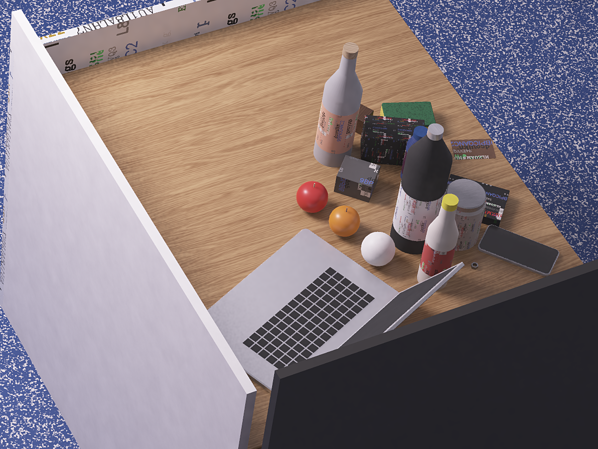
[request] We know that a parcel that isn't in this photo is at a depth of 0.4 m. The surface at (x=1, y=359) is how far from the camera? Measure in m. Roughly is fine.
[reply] 5.8 m.
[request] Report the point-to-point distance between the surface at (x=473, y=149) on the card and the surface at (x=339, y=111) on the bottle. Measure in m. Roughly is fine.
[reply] 0.3 m.
